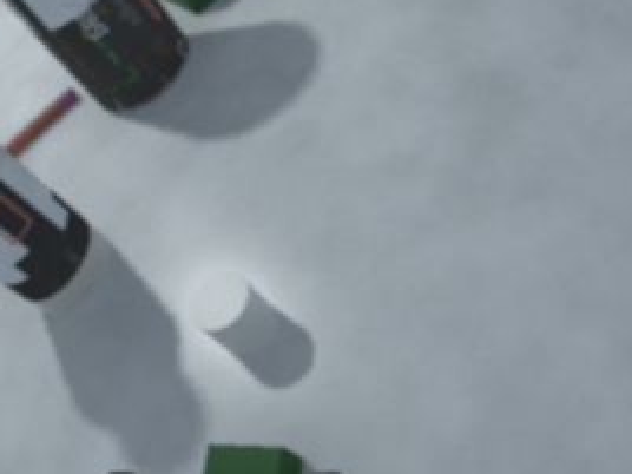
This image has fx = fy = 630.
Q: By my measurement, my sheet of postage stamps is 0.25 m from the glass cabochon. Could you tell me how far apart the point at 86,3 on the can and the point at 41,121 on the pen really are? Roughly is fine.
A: It comes to 0.12 m.
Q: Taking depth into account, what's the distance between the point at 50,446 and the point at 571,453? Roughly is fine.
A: Roughly 0.2 m.
